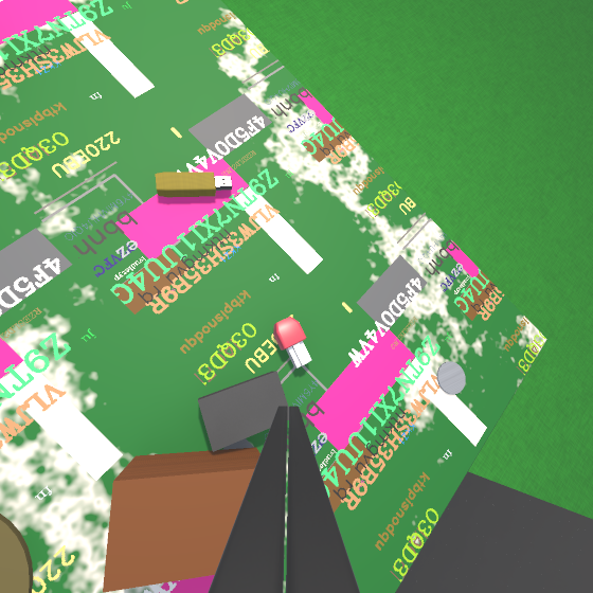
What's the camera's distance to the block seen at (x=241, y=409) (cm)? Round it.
20 centimetres

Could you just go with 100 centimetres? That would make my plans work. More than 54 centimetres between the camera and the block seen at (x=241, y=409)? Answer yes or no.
No

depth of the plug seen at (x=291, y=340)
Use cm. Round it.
22 centimetres

